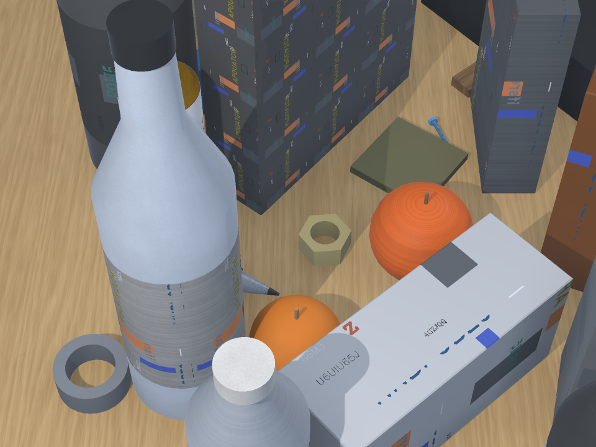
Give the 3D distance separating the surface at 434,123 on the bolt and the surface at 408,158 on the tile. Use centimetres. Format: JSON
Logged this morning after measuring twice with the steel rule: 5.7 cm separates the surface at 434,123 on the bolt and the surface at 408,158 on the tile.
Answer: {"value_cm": 5.7}
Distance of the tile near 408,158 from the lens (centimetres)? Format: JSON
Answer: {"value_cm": 109.8}
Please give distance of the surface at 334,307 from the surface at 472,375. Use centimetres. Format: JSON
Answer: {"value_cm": 17.8}
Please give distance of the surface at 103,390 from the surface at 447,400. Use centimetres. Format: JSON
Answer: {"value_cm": 27.7}
